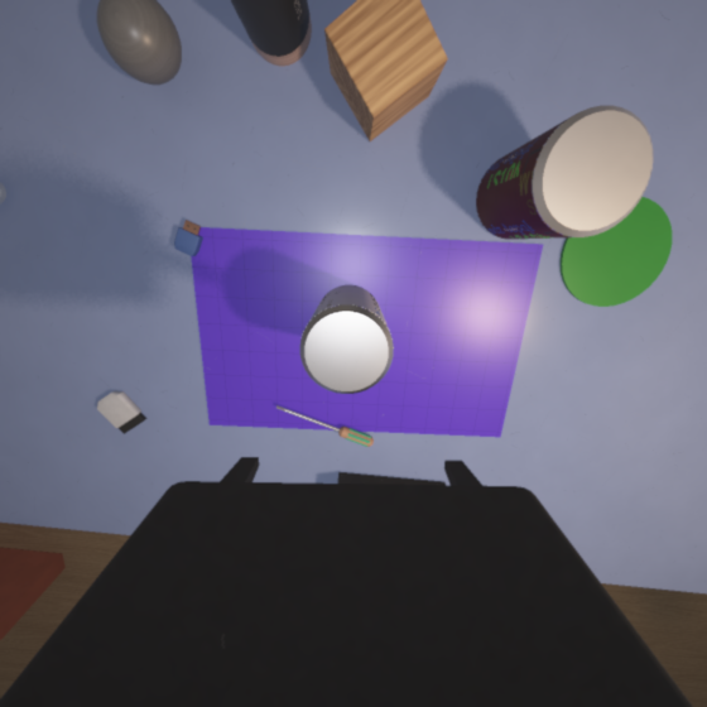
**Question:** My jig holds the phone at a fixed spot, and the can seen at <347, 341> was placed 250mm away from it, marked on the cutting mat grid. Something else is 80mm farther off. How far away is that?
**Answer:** That would be 330mm.

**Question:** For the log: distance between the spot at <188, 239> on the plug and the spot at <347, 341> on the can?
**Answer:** I get 226mm.

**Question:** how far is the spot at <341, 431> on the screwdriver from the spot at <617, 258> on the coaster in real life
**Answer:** Straight line: 376mm.

